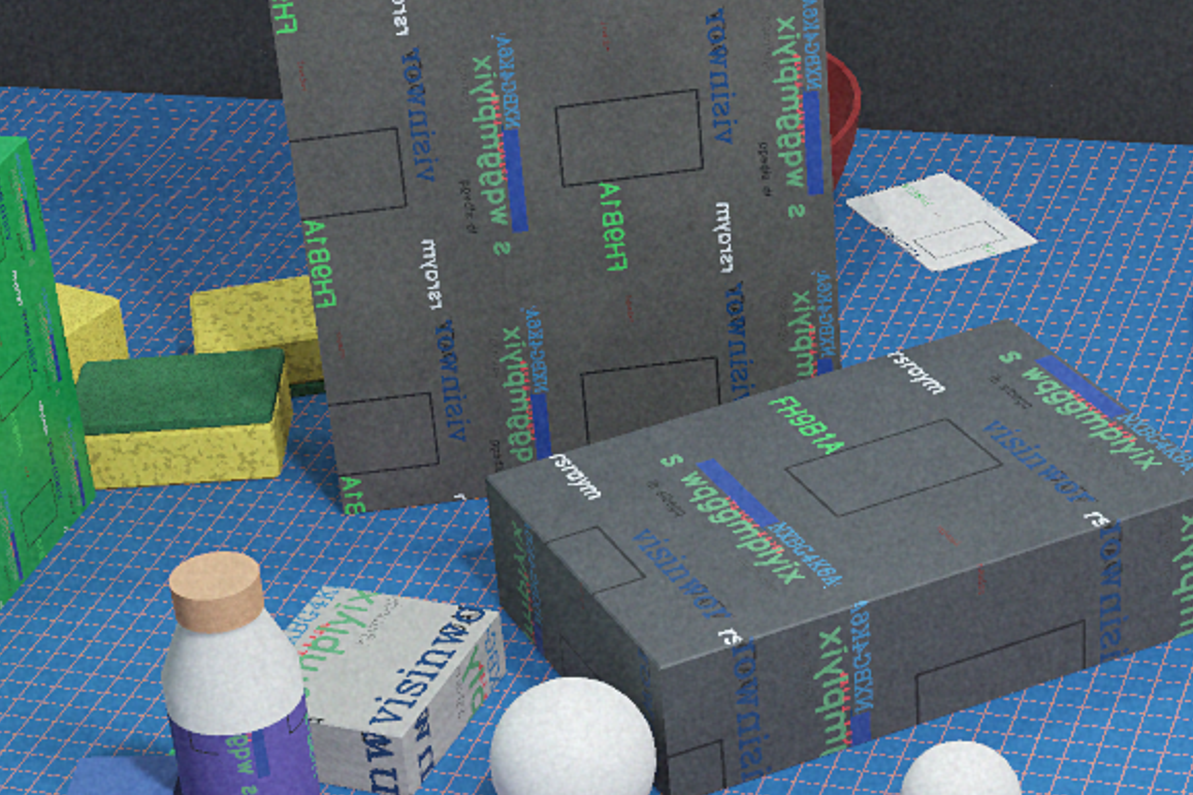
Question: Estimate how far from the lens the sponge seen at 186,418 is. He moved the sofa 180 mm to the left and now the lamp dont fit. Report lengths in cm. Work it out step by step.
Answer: Actual size ~ 8.7 cm
Opposite edges: (84, 426), (292, 411)
Size in pixels = sqrt((292 - 84)**2 + (426 - 411)**2) = 209 px
Focal length ~ 3300 px
Depth = focal length * actual size / size in pixels = 3300 * 8.7 / 209 = 137.4 cm
